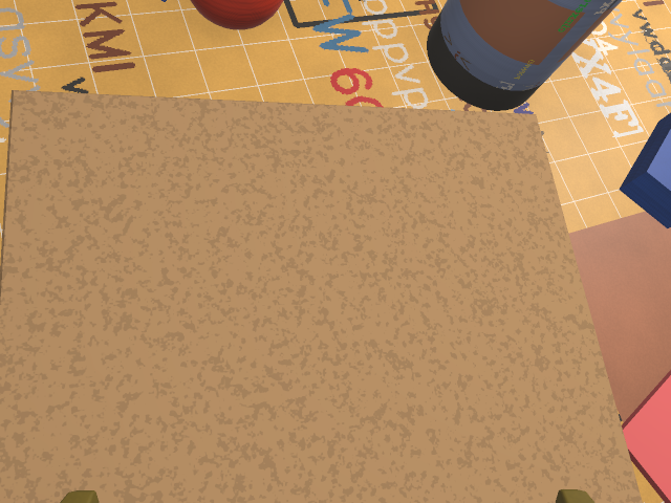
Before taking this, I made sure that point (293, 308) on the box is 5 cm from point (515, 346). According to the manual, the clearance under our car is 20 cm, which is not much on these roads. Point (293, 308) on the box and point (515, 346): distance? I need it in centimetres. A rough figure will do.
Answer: 5 cm
